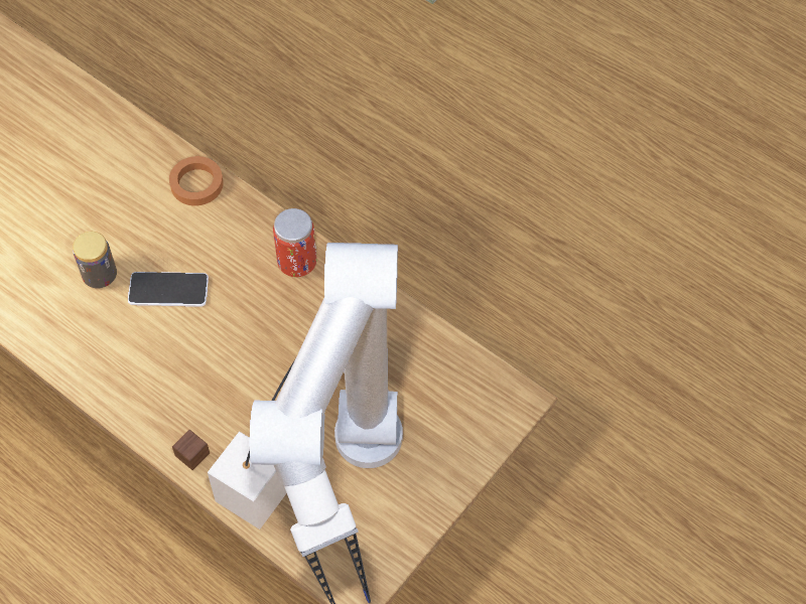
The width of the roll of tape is 0.11 metres.
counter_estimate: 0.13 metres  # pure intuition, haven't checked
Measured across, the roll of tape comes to 0.11 metres.
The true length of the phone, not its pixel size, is 0.16 metres.
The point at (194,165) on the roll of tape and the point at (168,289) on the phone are 0.3 metres apart.
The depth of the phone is 2.91 metres.
